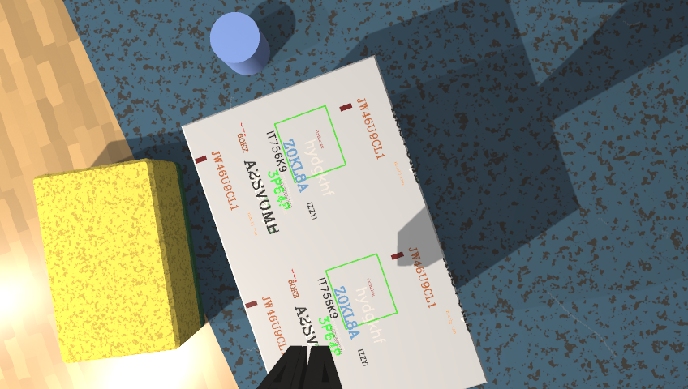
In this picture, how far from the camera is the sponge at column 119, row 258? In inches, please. approximately 8.5 in
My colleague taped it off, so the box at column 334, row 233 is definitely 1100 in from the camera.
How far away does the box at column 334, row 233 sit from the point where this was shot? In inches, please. 1100 in can't be right. It looks like about 5.7 in.
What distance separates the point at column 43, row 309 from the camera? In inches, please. approximately 10.2 in
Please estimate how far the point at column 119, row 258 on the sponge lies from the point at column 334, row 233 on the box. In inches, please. approximately 5.7 in
